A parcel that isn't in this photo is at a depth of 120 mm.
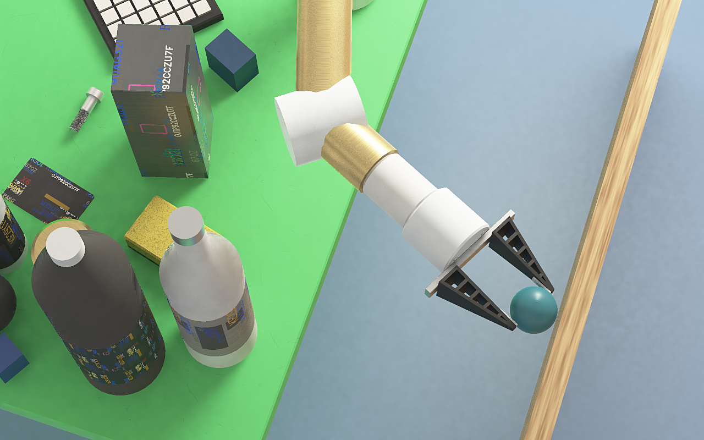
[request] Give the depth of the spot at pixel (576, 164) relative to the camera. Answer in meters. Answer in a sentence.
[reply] Its depth is about 2.34m.
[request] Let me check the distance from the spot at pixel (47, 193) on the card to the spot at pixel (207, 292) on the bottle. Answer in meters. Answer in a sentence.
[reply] That's roughly 0.34m.
